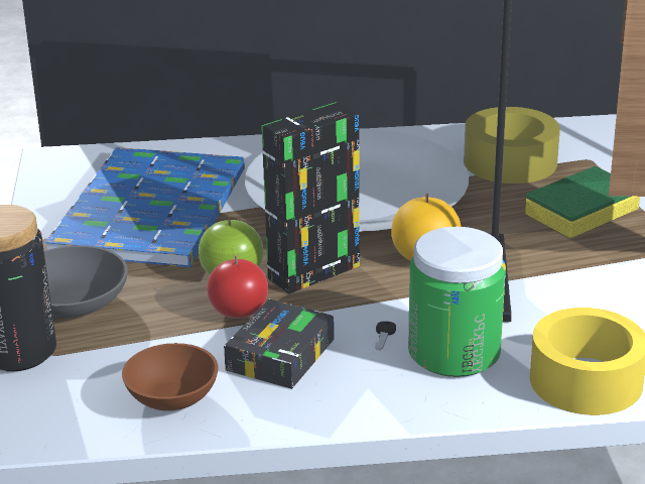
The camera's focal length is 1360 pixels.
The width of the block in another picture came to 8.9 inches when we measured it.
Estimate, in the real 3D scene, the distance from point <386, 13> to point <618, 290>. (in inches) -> 27.3 inches
